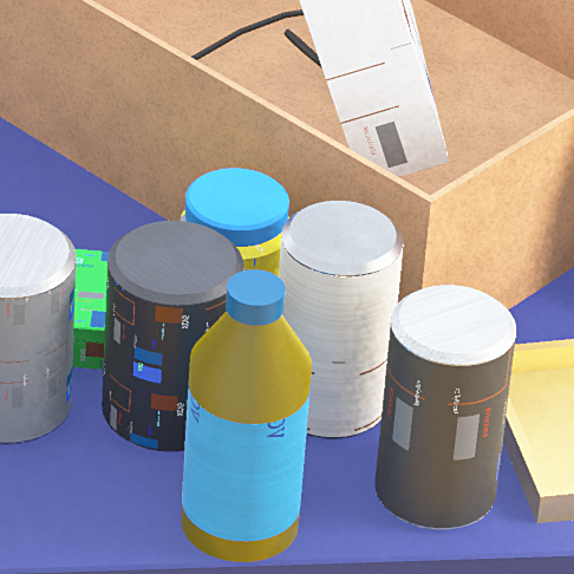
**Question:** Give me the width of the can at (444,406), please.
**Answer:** 0.07 metres

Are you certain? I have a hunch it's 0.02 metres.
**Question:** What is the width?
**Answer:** 0.07 metres

